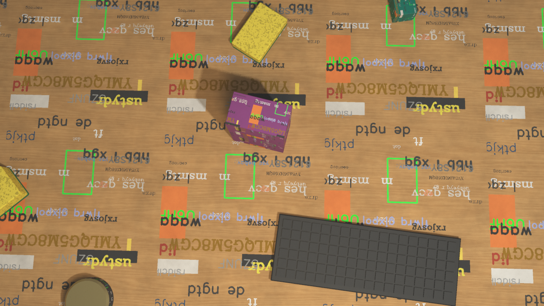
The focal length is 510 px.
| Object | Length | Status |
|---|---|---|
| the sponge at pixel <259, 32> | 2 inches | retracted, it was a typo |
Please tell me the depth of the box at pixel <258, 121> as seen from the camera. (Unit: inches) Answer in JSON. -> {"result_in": 34.1}
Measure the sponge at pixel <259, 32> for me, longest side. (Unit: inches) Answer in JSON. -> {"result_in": 4.4}
